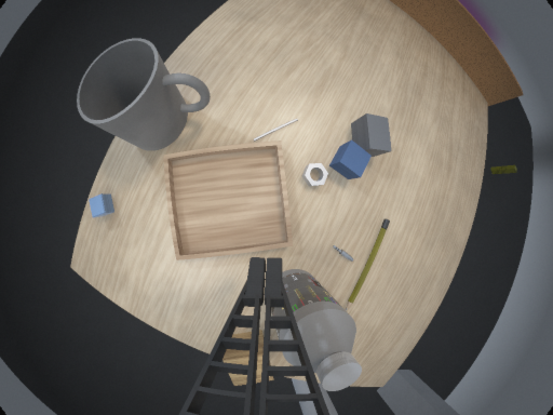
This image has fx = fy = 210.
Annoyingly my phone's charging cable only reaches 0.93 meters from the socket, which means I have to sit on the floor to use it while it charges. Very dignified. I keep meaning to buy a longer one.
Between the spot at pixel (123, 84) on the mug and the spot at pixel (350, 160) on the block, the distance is 0.277 meters.
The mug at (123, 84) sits 0.165 meters from the camera.
